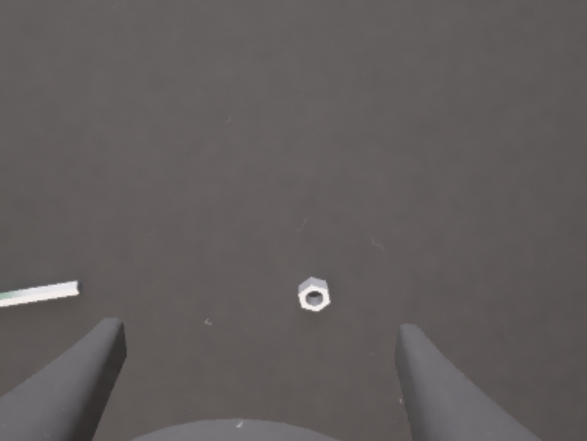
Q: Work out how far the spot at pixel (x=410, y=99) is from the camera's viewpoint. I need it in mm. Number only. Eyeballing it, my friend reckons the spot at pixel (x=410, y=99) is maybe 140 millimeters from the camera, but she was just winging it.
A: 231
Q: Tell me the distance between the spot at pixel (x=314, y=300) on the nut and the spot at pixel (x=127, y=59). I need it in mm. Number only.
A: 131
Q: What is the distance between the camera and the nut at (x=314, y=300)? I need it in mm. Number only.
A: 275
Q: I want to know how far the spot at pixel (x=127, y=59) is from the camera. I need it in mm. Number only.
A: 223
